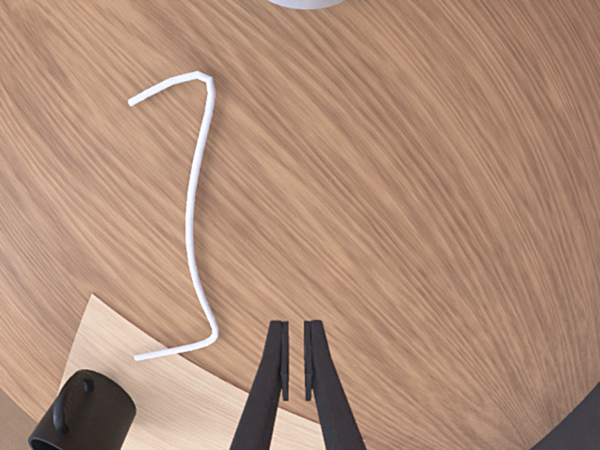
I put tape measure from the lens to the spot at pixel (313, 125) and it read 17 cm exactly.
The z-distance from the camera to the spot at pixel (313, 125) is 17 cm.
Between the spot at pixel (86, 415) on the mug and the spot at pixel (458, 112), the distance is 35.2 cm.
